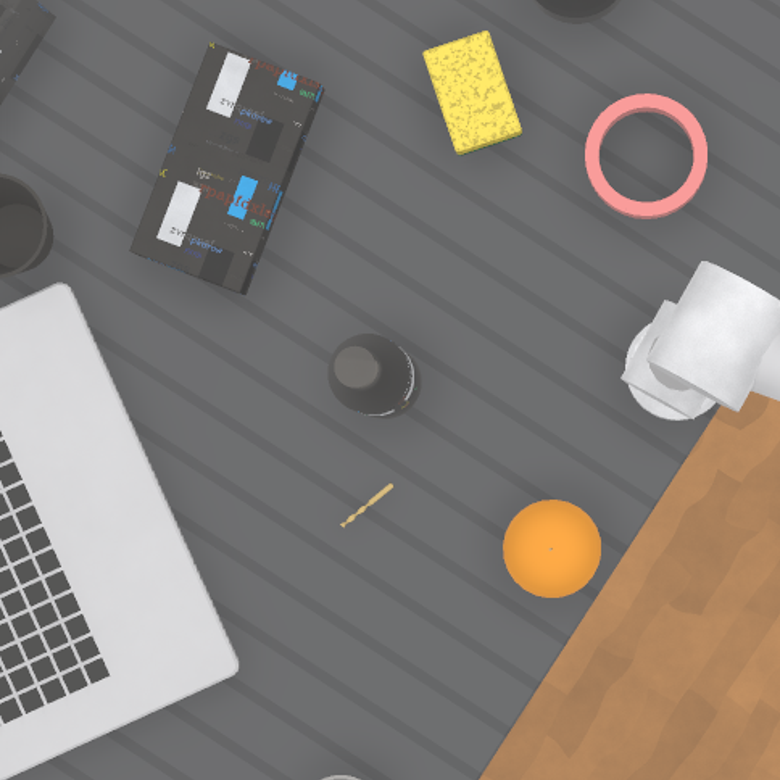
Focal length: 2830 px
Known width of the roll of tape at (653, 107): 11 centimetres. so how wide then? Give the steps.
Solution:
Actual size = 11.0 cm (as stated)
So the width is 11.0 cm.
